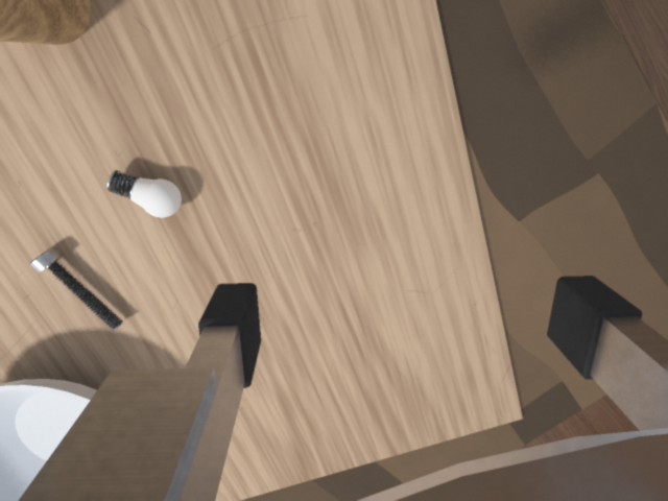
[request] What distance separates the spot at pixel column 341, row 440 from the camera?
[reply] about 30.8cm
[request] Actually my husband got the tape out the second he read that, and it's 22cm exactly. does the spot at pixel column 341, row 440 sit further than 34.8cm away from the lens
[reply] no
